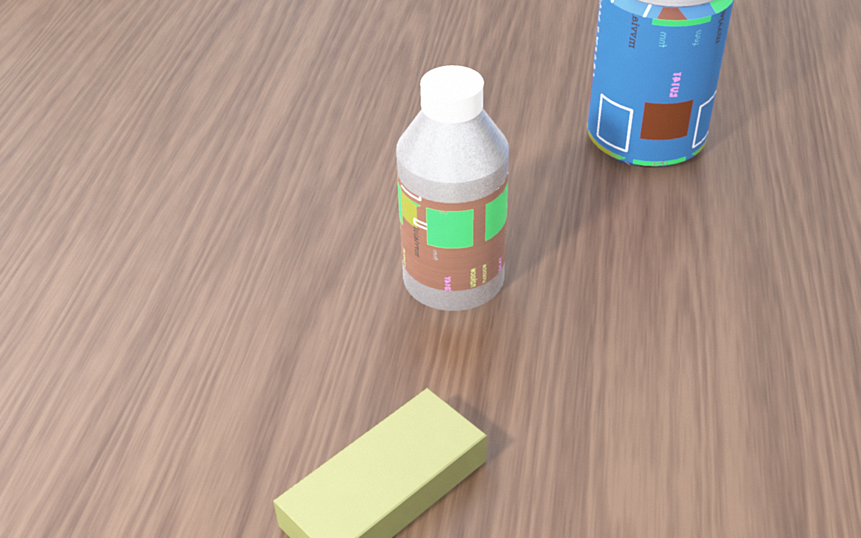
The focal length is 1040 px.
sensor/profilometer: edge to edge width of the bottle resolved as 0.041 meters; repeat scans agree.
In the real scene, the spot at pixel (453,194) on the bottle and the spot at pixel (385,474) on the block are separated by 0.104 meters, point to point.
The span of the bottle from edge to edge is 0.041 meters.
